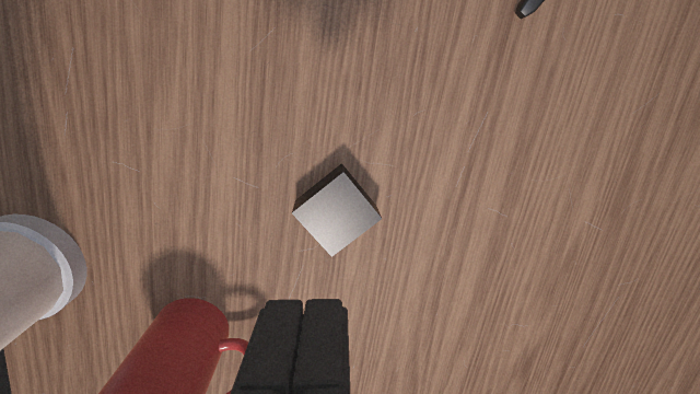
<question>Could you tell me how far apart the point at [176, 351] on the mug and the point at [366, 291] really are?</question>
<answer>roughly 16.1 cm</answer>
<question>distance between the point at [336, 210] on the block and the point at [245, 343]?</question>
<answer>roughly 14.3 cm</answer>
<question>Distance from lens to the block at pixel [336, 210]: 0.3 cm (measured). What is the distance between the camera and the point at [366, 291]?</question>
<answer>roughly 32.1 cm</answer>
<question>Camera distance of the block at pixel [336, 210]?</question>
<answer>That 0.3 cm doesn't fit this picture. I'd estimate 26 cm.</answer>
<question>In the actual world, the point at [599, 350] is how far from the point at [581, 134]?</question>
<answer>roughly 23.7 cm</answer>
